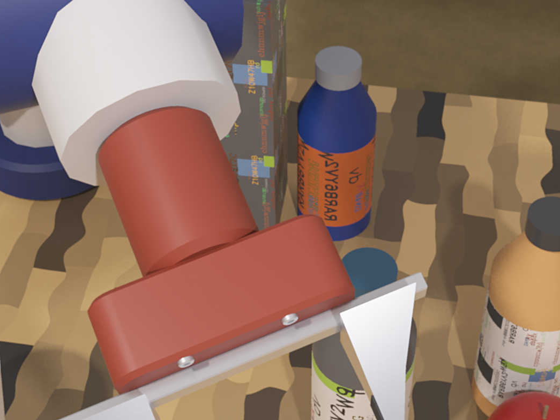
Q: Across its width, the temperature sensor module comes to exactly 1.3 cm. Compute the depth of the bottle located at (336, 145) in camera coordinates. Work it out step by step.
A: Actual size ≈ 5.2 cm
Endpoints: (297, 143), (374, 143)
Apparent size = 374 − 297 = 77 px
Focal length ≈ 1180 px
Depth = focal length × actual size ÷ apparent size = 1180 × 5.2 ÷ 77 = 79.7 cm
